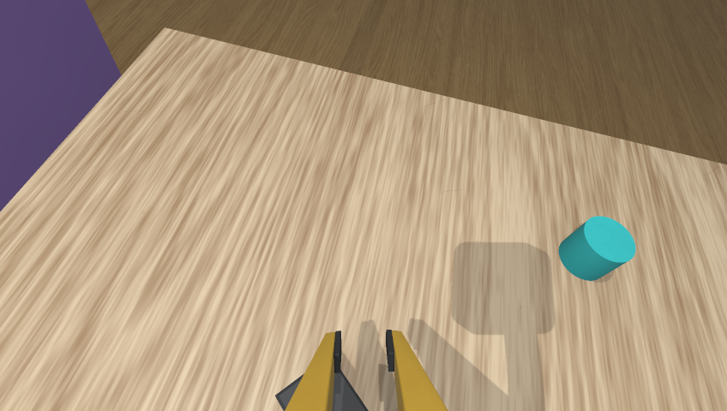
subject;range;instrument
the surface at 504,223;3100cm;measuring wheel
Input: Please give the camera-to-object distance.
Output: It looks closer to 25.7cm, so I'd double-check that 3100cm.
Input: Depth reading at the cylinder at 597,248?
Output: About 22.2cm.
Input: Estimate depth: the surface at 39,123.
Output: Around 31.7cm.
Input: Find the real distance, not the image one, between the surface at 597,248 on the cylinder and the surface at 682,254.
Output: About 9.2cm.
